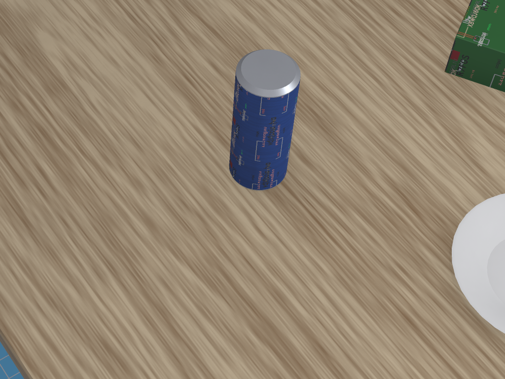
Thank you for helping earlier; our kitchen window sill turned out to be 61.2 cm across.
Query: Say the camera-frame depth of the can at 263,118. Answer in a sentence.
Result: That's 79.9 cm.
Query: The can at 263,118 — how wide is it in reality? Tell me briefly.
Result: Approximately 5.1 cm.
